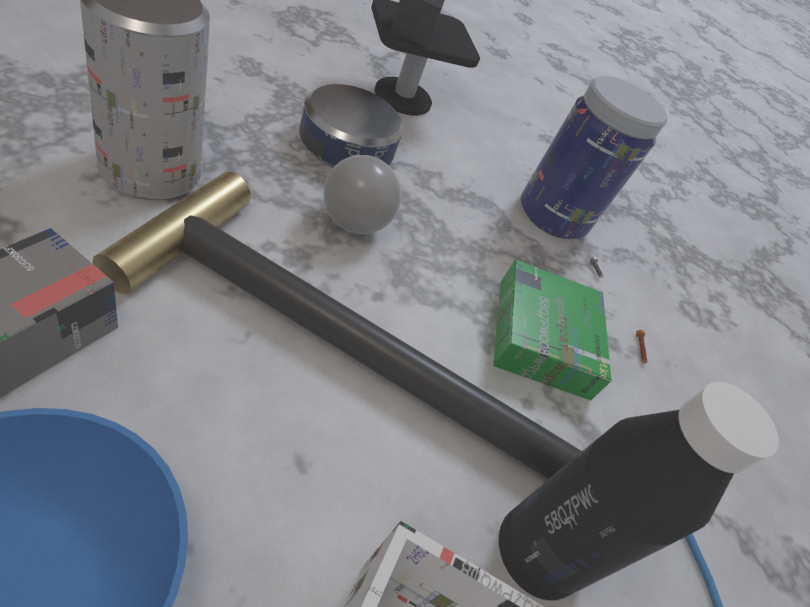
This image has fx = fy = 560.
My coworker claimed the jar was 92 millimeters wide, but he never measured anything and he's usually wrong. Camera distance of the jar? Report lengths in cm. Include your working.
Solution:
Real size ~ 6.8 cm
Endpoints: (556, 136), (626, 182)
Apparent size = sqrt((626 - 556)**2 + (182 - 136)**2) = 84 px
Distance = focal length * real size / apparent size = 560 * 6.8 / 84 = 45.3 cm
